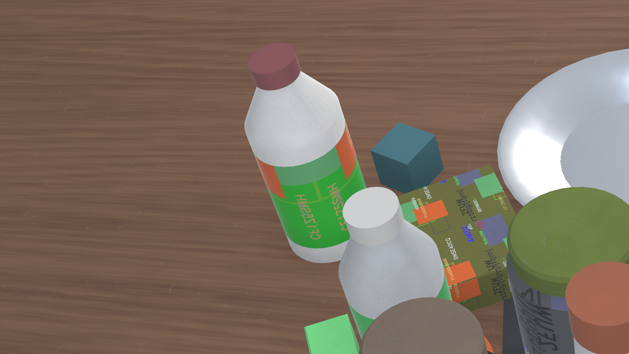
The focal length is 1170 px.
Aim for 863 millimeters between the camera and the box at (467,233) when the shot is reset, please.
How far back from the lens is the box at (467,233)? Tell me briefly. Its depth is about 733 millimeters.
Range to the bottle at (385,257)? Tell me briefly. Depth: 609 millimeters.
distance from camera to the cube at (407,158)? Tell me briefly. About 795 millimeters.
